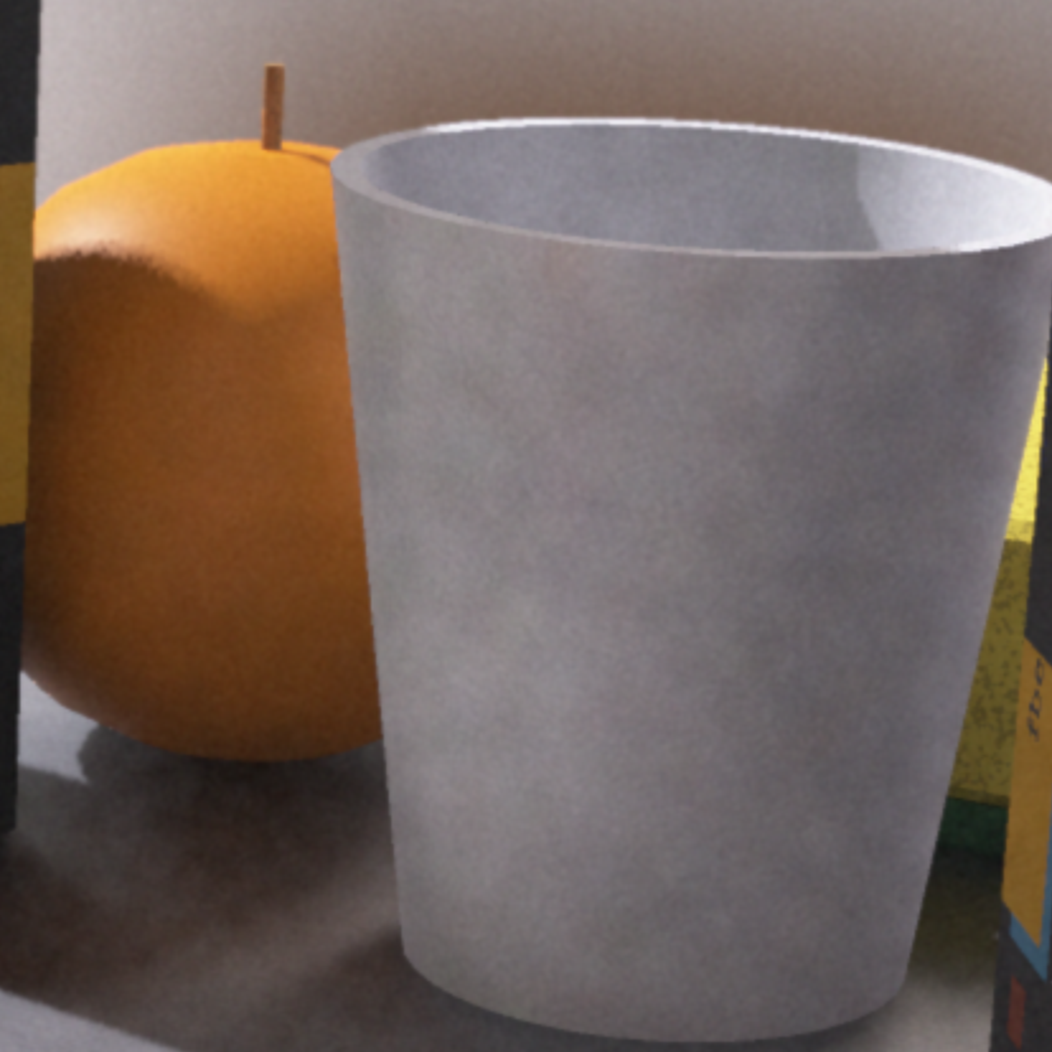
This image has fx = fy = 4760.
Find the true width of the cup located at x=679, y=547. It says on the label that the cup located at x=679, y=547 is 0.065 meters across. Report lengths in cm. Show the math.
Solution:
True size ≈ 6.5 cm (from the question)
Answer: 6.5 cm
